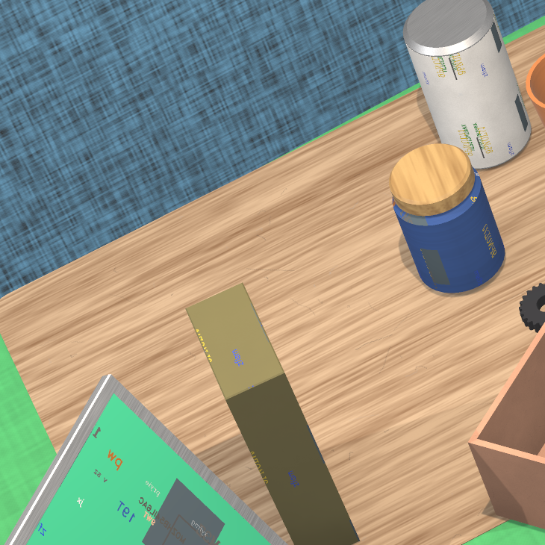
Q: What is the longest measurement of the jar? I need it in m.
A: 0.11 m
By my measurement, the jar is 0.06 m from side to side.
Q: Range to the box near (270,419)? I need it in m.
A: 1.78 m
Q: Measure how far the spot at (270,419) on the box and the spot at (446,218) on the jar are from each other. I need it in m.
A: 0.23 m
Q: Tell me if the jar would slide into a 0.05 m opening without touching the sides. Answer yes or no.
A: no
